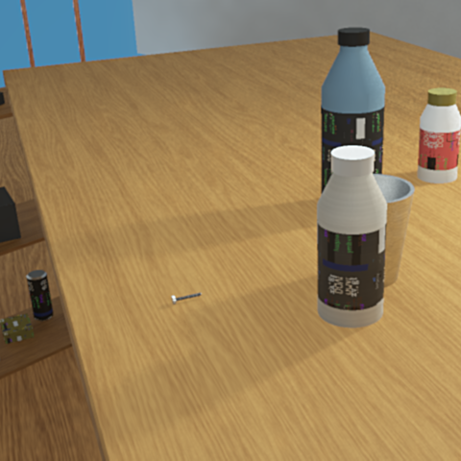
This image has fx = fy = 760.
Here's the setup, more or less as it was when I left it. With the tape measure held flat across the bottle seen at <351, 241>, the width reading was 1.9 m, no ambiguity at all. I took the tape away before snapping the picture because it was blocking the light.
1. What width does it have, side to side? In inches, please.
I think there's been a mix-up: it looks like 1.9 inches, not 1.9 m.
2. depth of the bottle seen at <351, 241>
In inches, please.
Depth: 21.2 inches.
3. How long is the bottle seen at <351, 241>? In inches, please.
Somewhere around 5.3 inches.
